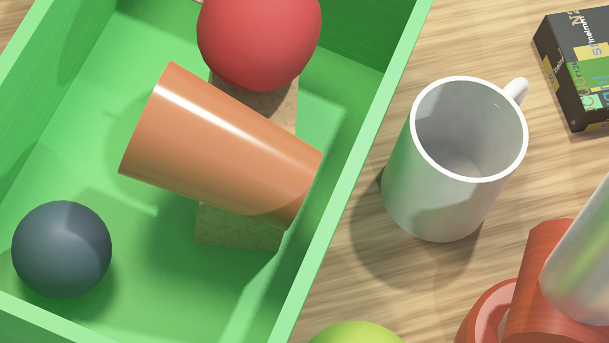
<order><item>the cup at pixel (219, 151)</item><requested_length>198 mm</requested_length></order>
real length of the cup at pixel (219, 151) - 97 mm
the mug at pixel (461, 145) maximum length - 108 mm
